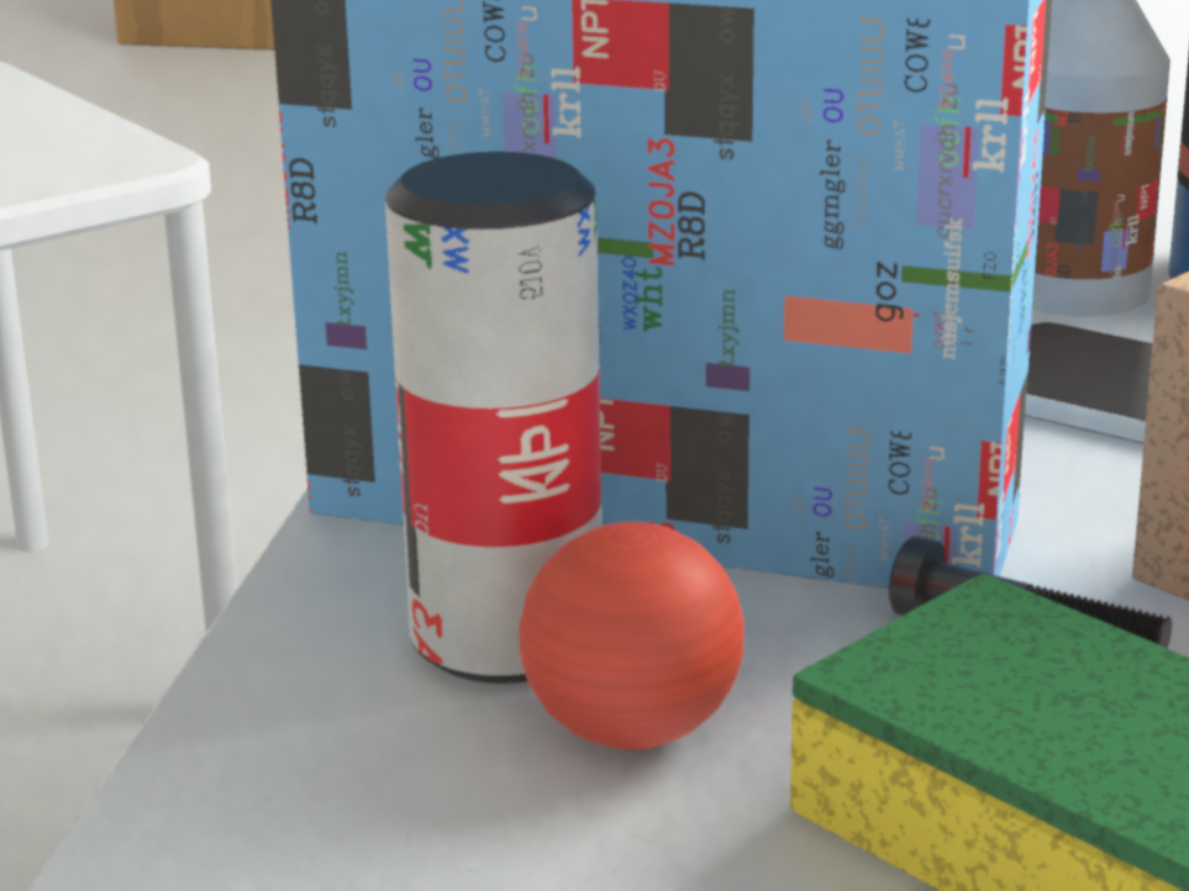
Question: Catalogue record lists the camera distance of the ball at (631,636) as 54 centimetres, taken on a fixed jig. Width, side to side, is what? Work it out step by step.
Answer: Distance from the camera: about 54.0 cm, as given
Opposite edges: (551, 715), (710, 556)
Apparent size = sqrt((710 - 551)^2 + (715 - 556)^2) = 225 px
Focal length: about 2190 px
True size = distance from the camera * apparent size / focal length = 54.0 * 225 / 2190 = 5.5 cm
